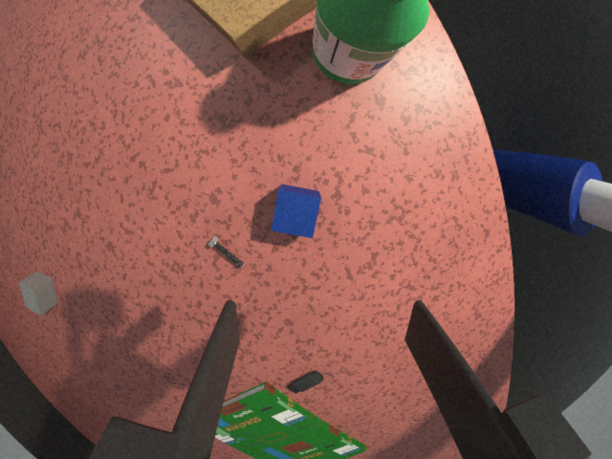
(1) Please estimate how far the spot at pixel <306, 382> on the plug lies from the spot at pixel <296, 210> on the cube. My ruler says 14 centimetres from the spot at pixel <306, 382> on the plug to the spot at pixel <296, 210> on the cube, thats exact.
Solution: 14 centimetres
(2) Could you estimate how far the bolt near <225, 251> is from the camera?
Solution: 15.8 centimetres
